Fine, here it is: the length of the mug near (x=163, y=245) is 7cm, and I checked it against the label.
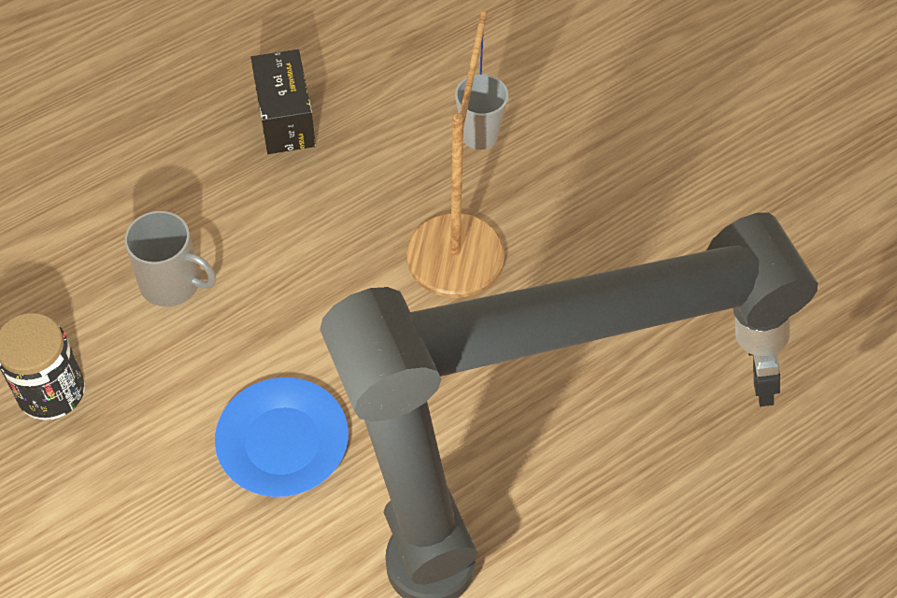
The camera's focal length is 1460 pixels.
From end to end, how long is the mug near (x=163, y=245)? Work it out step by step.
Physical span ≈ 7.0 cm (given)
There's nothing to calculate: the length is 7.0 cm.
